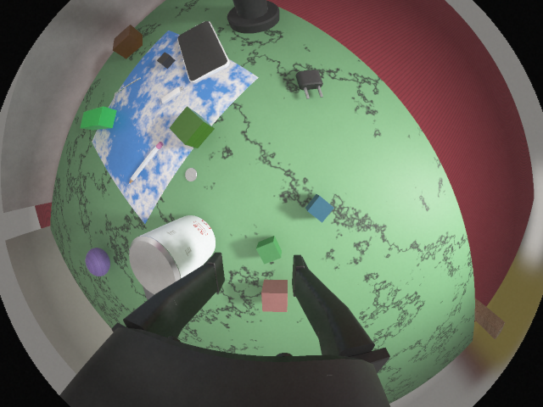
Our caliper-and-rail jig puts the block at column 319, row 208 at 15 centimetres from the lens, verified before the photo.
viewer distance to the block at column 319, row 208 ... 15 centimetres
